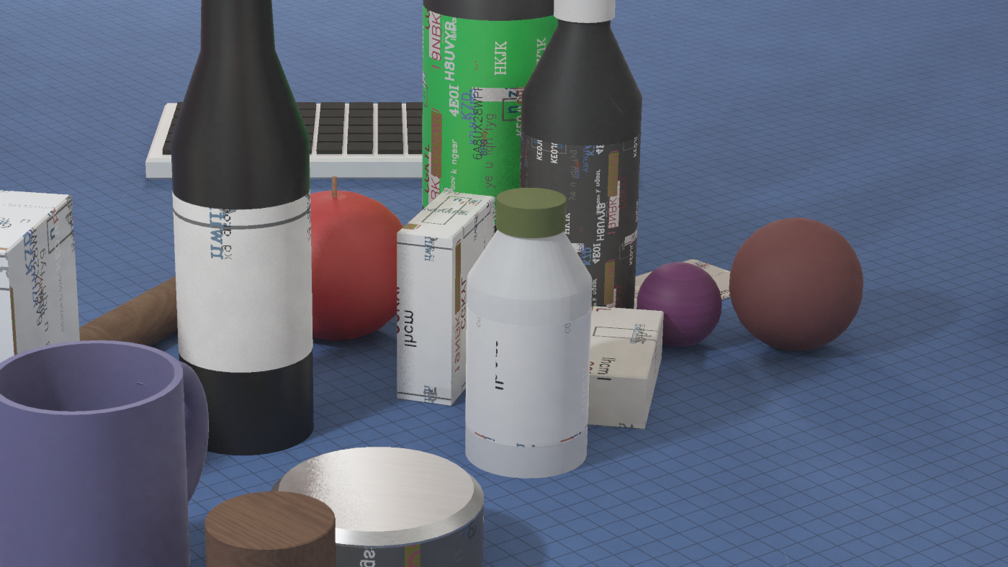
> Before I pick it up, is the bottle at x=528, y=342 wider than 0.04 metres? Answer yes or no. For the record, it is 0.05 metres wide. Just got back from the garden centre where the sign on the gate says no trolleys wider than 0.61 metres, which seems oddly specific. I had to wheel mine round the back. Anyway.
yes
